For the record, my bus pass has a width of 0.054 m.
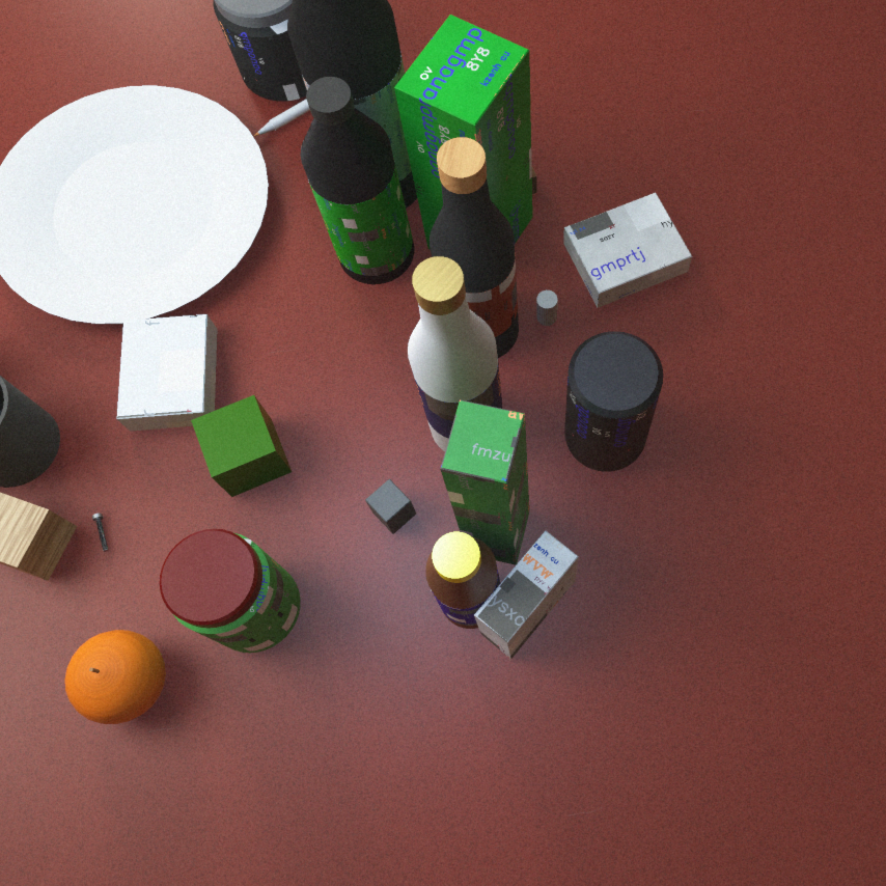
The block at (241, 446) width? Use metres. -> roughly 0.055 m
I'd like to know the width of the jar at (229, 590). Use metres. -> 0.068 m
